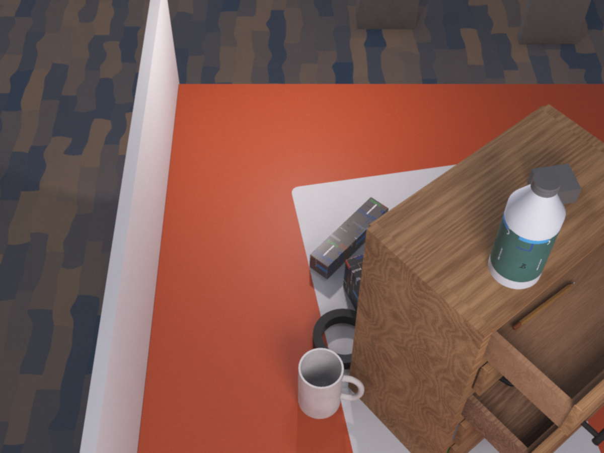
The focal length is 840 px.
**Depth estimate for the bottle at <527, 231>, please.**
925 millimeters.

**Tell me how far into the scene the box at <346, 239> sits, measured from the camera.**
1554 millimeters.

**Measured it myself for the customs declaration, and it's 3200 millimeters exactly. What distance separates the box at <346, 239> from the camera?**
3200 millimeters.

